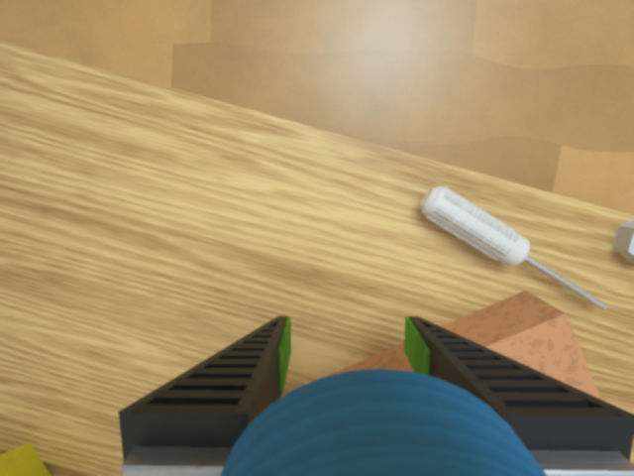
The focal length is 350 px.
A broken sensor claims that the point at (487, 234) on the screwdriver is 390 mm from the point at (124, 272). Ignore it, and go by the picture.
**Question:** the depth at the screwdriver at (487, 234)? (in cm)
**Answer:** Approximately 16.4 cm

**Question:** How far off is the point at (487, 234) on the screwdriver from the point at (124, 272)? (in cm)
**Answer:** Approximately 18.8 cm

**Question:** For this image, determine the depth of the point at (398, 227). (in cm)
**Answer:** Approximately 18.1 cm

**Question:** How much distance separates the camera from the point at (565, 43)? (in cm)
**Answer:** Approximately 16.6 cm

